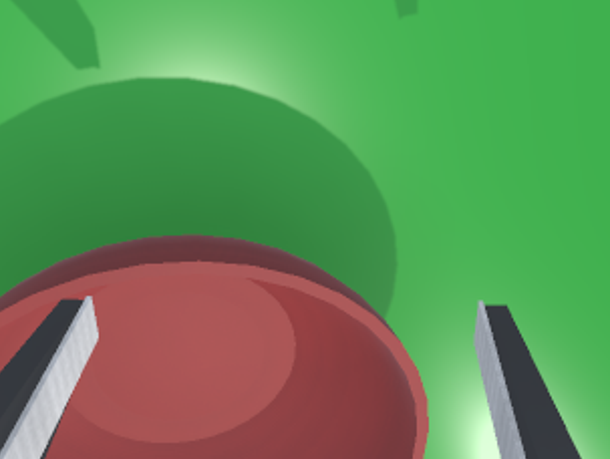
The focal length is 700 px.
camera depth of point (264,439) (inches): 8.4
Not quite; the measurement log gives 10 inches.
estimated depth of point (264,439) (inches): 10
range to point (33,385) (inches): 4.8
